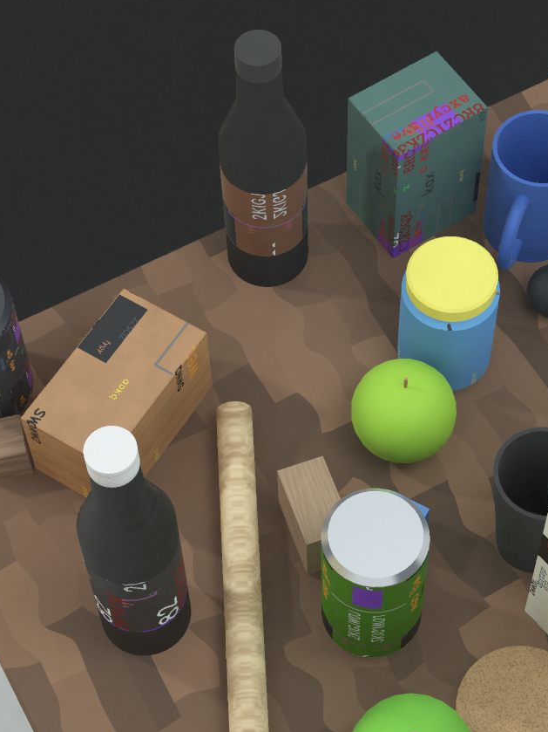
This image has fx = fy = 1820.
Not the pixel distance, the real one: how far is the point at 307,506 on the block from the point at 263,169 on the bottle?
About 22.6 centimeters
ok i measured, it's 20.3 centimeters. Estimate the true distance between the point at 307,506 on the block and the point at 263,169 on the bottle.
20.3 centimeters
